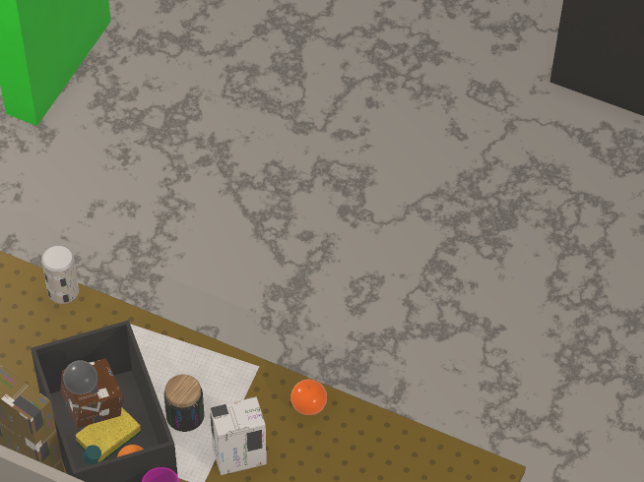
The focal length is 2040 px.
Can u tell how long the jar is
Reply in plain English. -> The longest visible dimension of the jar is 0.12m.
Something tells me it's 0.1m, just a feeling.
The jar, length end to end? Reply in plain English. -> The overall length of the jar works out to 0.12m.
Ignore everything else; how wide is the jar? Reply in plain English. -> The jar has a width of 0.08m.
